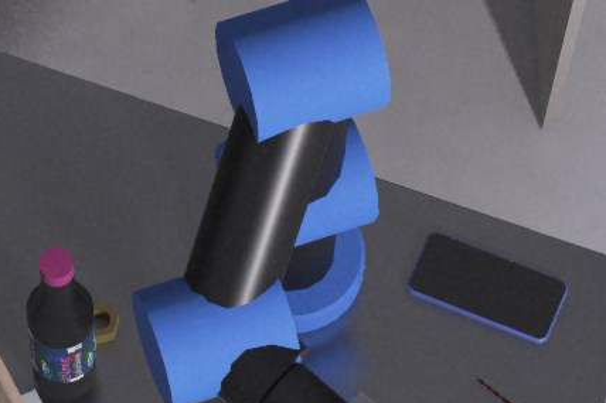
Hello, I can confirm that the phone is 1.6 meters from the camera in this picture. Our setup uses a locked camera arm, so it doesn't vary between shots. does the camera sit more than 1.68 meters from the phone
no
